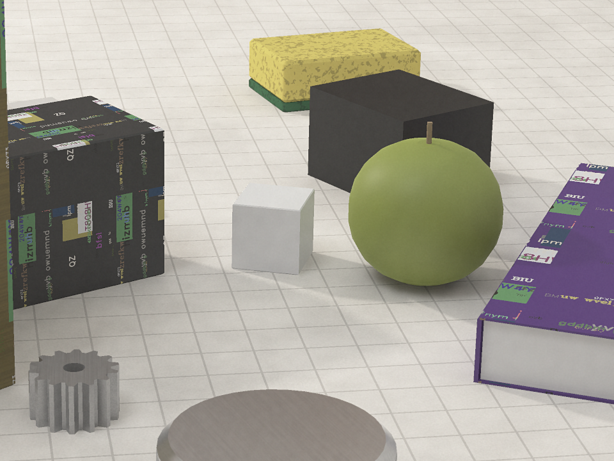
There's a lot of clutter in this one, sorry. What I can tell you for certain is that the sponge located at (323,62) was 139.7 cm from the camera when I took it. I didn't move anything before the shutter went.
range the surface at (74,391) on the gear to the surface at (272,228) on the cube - 22.8 cm
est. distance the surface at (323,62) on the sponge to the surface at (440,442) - 53.9 cm
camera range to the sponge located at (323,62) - 139.7 cm
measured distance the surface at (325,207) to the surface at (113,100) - 27 cm
